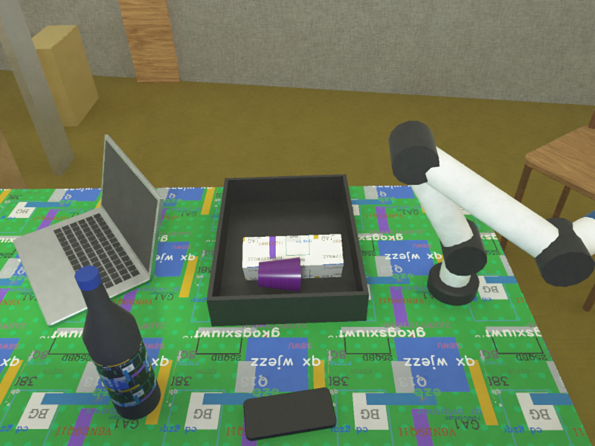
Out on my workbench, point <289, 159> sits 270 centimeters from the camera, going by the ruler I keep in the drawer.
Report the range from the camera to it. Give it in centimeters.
270 centimeters.

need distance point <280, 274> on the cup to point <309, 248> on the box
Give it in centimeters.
10.9 centimeters.

